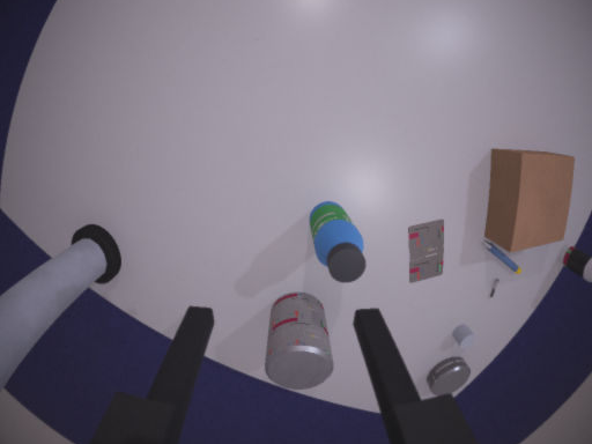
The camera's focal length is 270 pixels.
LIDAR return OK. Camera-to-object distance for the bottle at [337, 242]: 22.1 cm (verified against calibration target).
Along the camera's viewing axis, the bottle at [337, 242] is 22.1 cm out.
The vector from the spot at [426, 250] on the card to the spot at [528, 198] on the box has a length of 15.9 cm.
